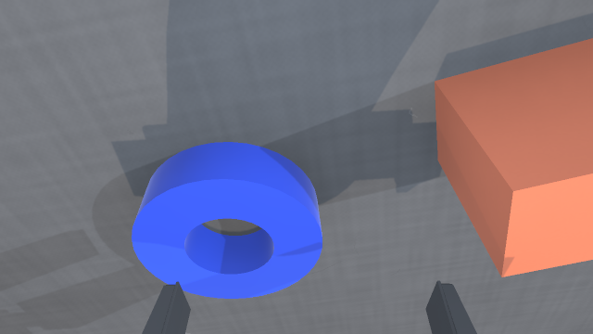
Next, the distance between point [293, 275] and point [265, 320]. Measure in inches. about 2.9 in
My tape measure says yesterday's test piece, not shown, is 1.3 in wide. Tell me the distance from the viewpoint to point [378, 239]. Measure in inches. about 6.6 in
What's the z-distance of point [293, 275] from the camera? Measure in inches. about 5.8 in
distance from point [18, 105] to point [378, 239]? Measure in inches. about 5.6 in
